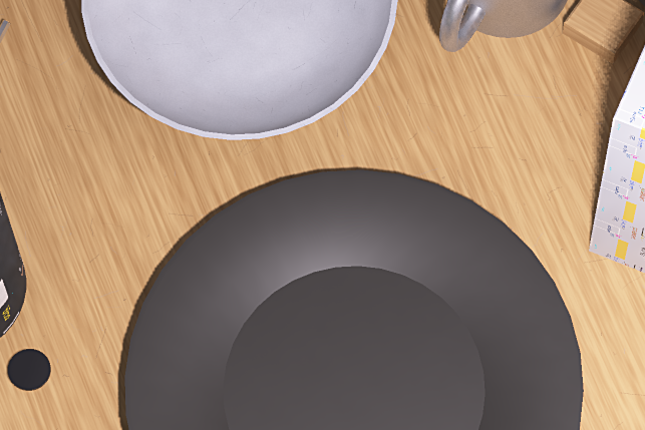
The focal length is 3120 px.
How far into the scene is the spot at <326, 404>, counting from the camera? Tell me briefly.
1.59 metres or so.
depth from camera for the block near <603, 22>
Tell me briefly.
Somewhere near 1.65 metres.
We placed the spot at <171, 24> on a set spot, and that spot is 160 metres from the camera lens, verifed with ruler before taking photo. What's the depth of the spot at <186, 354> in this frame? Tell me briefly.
Somewhere near 1.6 metres.
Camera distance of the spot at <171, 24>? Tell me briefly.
Roughly 1.67 metres. The 160 metres figure must have the wrong number or unit.
